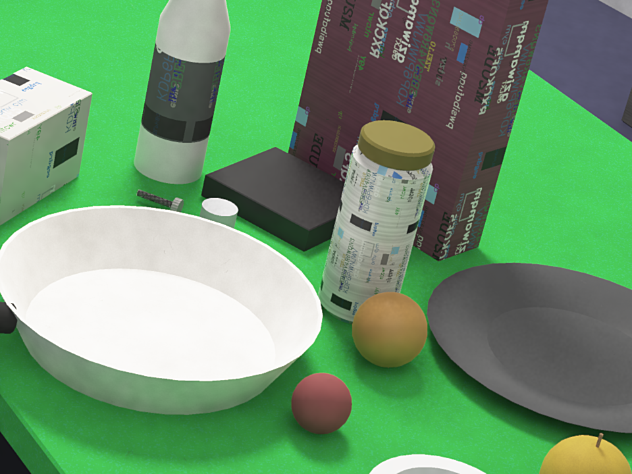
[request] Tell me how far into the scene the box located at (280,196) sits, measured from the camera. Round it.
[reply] 1.6 m
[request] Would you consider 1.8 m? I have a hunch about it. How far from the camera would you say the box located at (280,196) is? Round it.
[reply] 1.6 m
